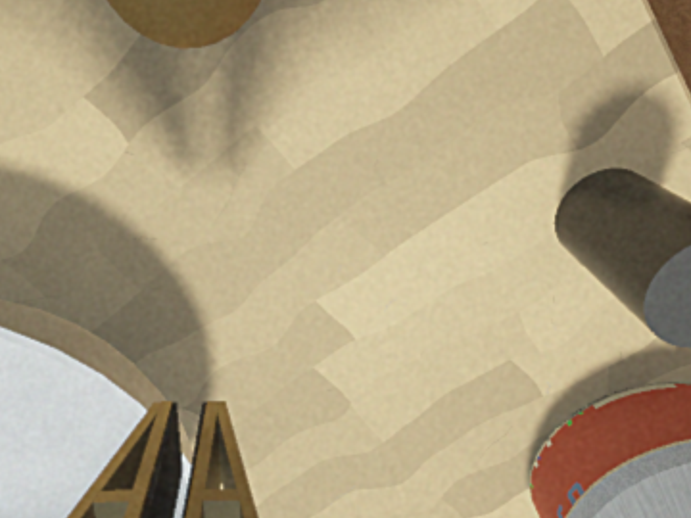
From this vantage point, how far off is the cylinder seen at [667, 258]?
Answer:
13.4 cm.
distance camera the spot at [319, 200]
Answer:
17.1 cm.
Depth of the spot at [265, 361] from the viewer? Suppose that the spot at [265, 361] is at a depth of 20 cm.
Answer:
20 cm.
